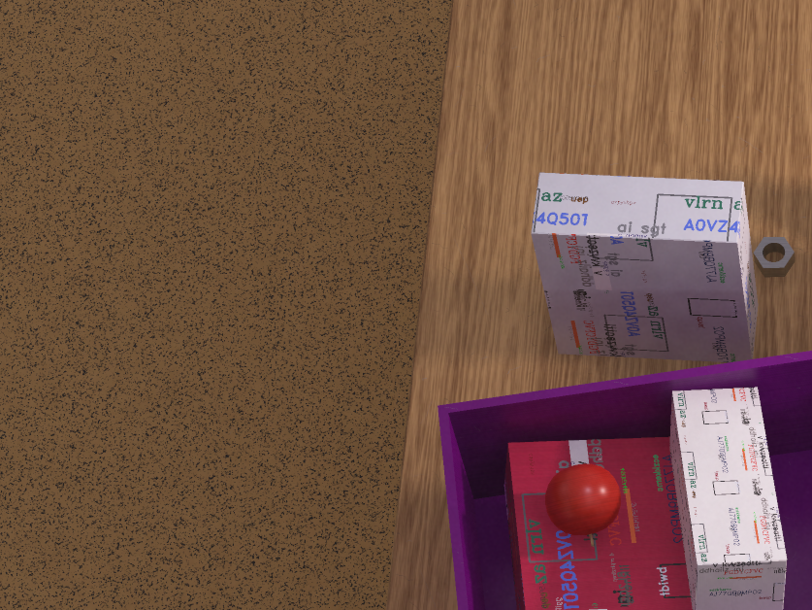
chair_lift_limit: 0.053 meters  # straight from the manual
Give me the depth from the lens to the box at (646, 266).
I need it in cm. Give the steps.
Physical size ≈ 18.9 cm
Edges: (537, 263), (754, 272)
Size in pixels = √((754 - 537)² + (272 - 263)²) = 217 px
Focal length ≈ 3440 px
Depth = focal length · physical size / size in pixels = 3440 · 18.9 / 217 = 299.6 cm
